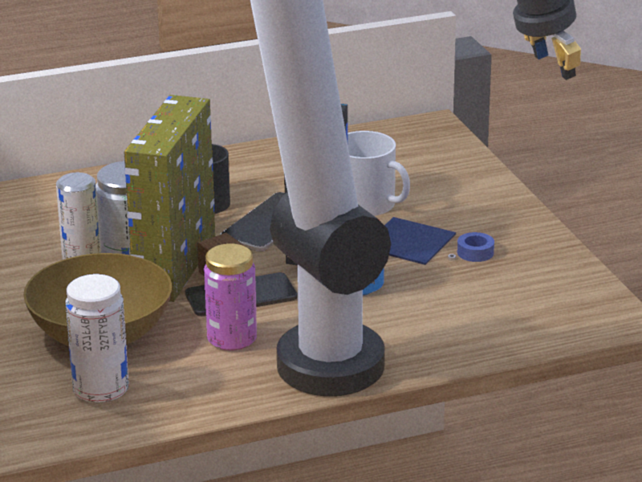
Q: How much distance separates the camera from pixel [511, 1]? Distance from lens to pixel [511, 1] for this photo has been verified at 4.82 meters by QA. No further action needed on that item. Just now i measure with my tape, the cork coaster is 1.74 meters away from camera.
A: 4.82 meters.
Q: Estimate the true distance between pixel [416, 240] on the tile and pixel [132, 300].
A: 0.43 meters.
